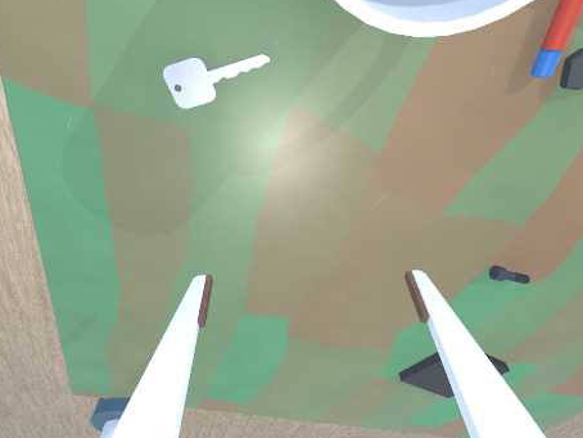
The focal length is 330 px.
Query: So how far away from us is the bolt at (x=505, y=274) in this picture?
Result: 27.7 cm
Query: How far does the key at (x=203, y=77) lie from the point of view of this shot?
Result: 17.7 cm
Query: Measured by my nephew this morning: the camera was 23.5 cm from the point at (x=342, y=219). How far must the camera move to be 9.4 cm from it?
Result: 14.1 cm
